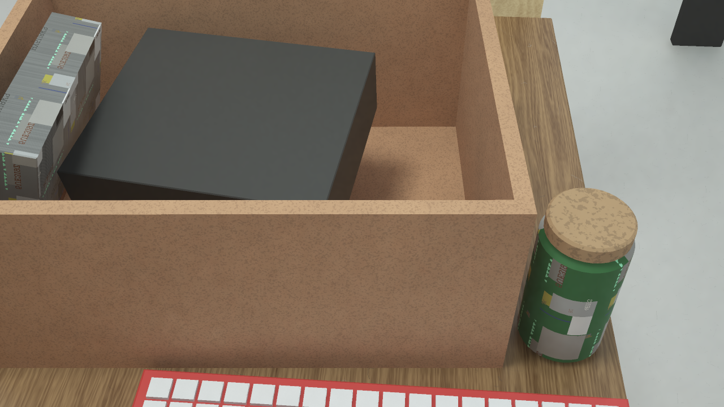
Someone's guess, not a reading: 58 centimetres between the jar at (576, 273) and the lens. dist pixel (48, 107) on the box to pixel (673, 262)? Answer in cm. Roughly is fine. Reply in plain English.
The distance is about 158 centimetres.

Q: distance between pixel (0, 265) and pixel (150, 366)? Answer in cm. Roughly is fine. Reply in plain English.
Just about 14 centimetres.

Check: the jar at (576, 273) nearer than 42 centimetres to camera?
no

